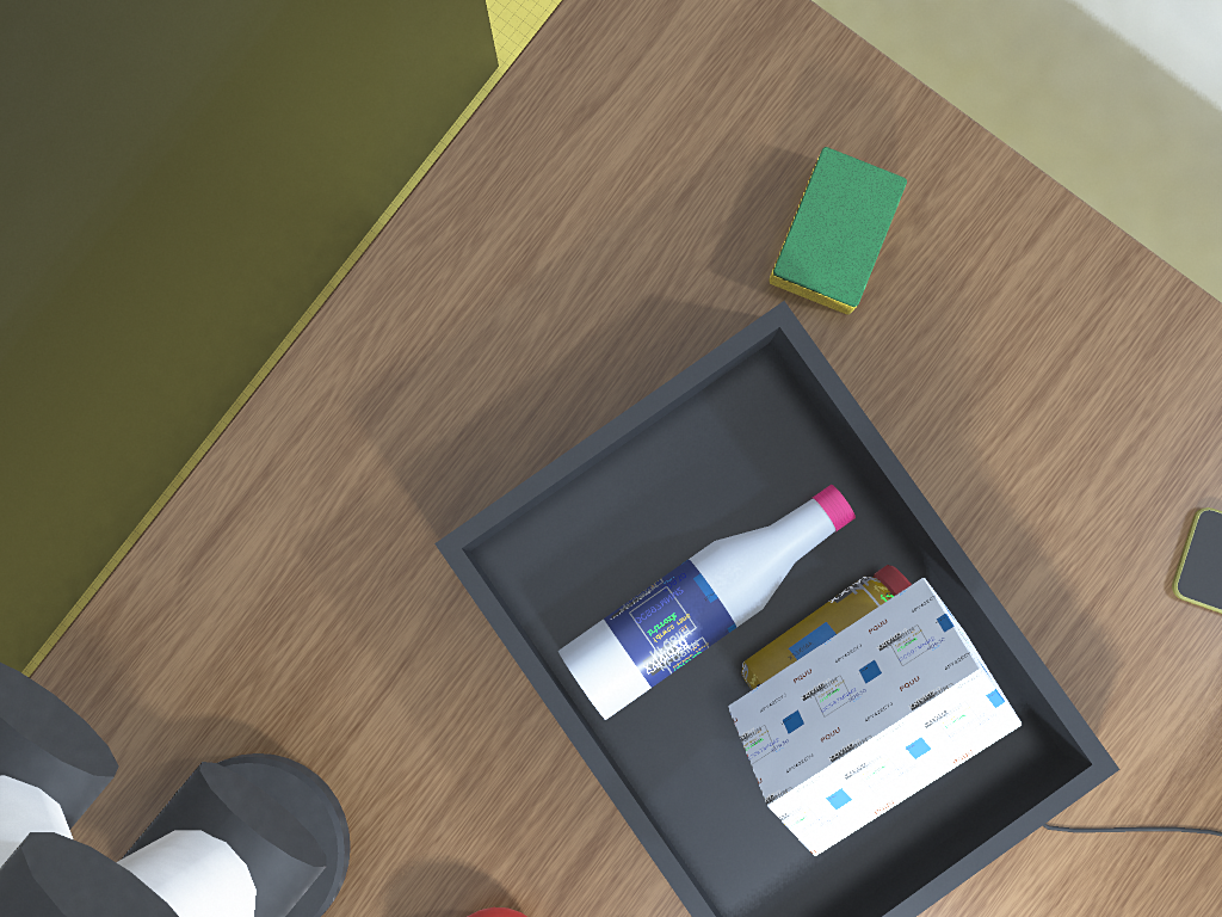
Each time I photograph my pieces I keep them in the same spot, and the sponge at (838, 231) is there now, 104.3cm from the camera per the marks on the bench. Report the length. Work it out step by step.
Distance = 104.3 cm (from the question)
Edges: (811, 298), (865, 162)
Apparent size = sqrt((865 - 811)^2 + (298 - 162)^2) = 146 px
Focal length ≈ 1660 px
True size = distance * apparent size / focal length = 104.3 * 146 / 1660 = 9.2 cm
